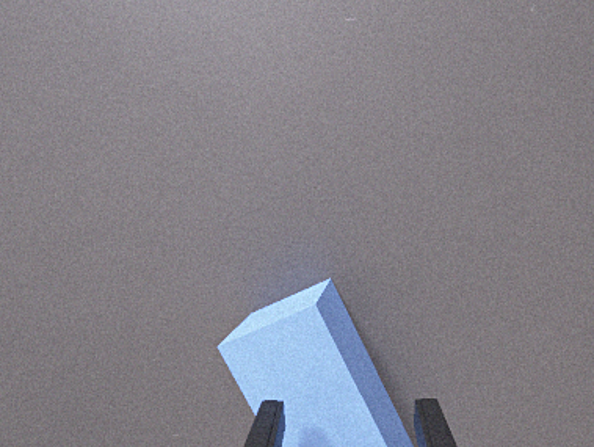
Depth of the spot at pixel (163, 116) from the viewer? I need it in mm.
181
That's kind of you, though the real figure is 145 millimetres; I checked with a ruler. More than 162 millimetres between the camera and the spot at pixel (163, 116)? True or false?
False
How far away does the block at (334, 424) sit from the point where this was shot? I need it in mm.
112
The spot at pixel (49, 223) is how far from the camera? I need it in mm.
161
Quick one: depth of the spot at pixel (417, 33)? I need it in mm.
122
